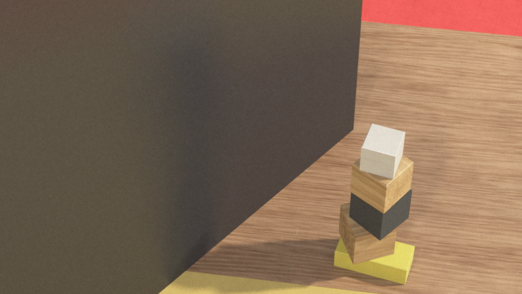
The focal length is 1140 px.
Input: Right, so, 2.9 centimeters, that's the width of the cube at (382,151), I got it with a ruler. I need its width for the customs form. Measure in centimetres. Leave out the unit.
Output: 2.9
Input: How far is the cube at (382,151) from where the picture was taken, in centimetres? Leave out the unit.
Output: 79.6
